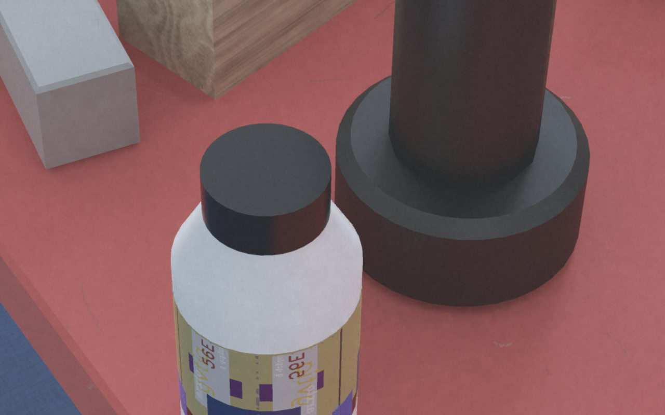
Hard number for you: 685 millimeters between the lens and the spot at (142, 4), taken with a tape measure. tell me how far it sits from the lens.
685 millimeters

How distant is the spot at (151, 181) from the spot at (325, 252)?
approx. 157 millimeters

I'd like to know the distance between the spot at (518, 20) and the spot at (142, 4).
approx. 180 millimeters

